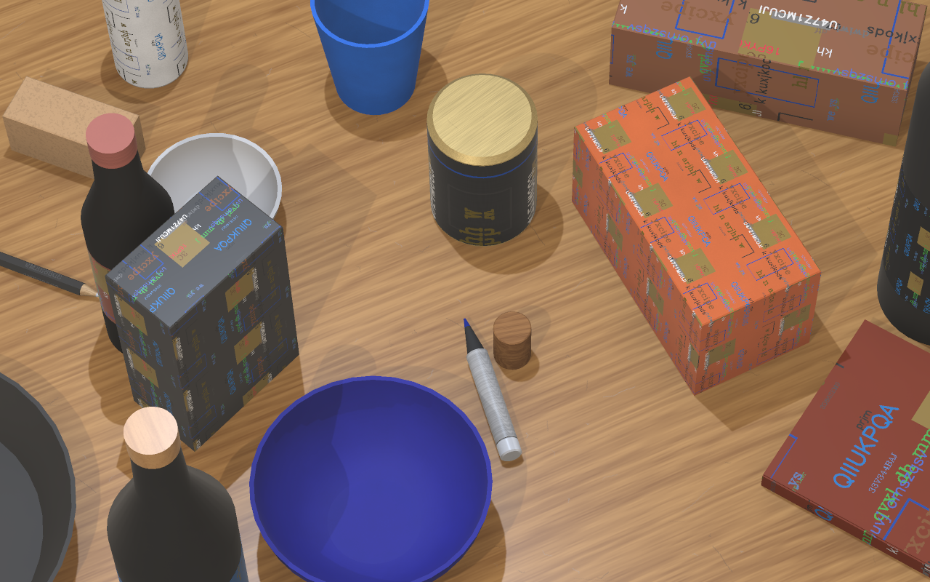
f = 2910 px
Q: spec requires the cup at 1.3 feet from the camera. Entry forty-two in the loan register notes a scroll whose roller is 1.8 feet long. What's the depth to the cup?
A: 6.6 feet
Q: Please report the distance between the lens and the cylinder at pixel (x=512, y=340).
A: 6.4 feet
